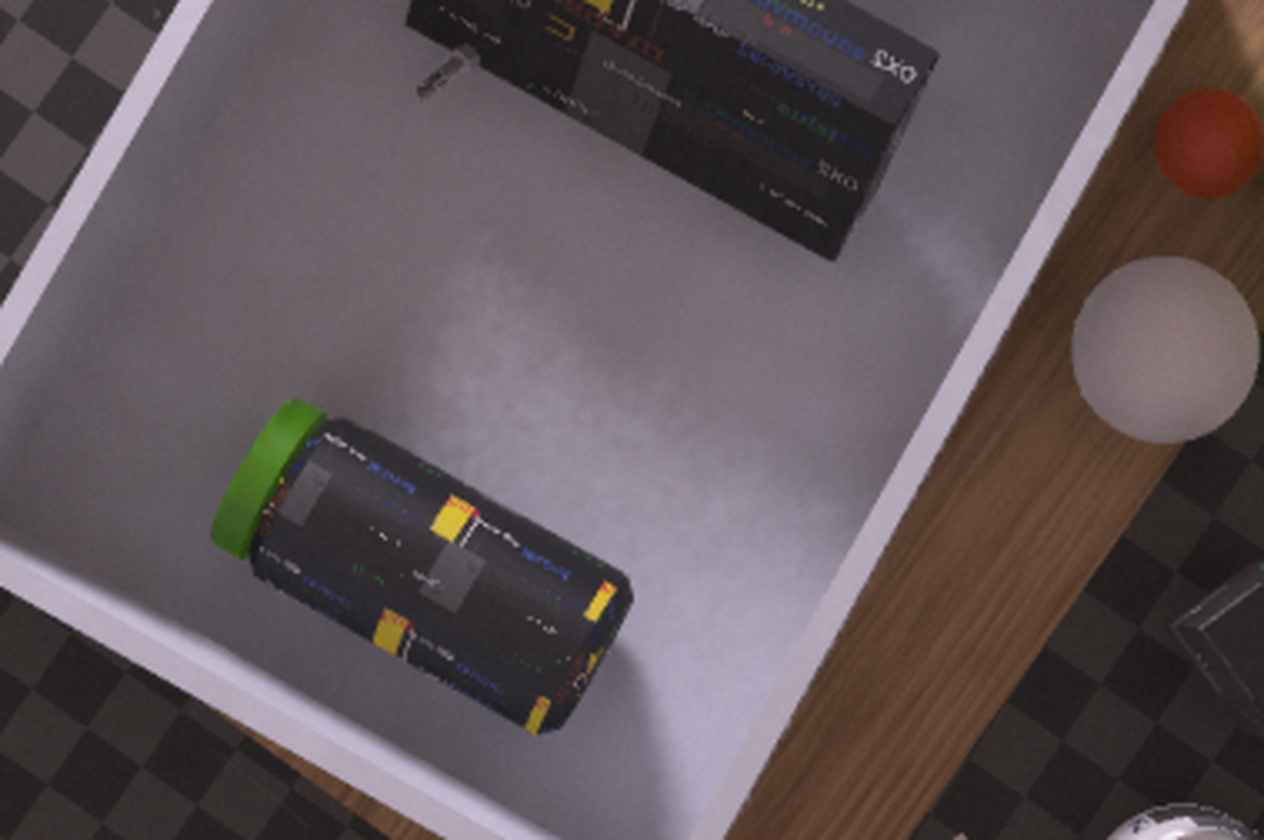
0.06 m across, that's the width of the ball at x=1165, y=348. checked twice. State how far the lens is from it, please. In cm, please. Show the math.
Real size ~ 6.0 cm, as given
Endpoints: (1072, 350), (1255, 350)
Size in the image = 1255 - 1072 = 183 px
Focal length ~ 4570 px
Distance = focal length * real size / size in the image = 4570 * 6.0 / 183 = 149.8 cm
